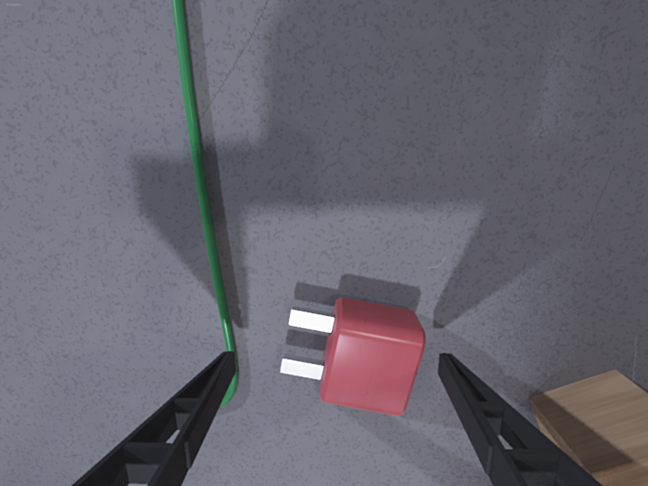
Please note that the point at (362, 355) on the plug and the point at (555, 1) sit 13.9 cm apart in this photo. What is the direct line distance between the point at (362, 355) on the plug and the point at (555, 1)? 13.9 cm
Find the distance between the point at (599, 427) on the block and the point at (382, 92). 15.2 cm
